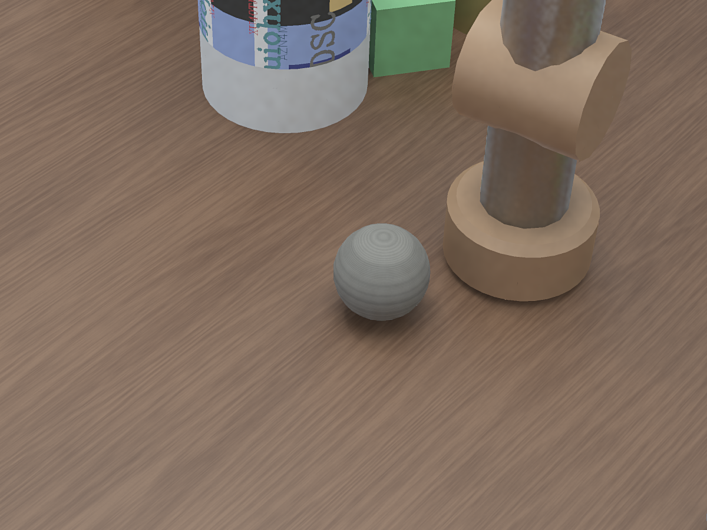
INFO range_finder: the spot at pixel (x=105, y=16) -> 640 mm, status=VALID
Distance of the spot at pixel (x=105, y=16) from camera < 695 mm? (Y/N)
Y.
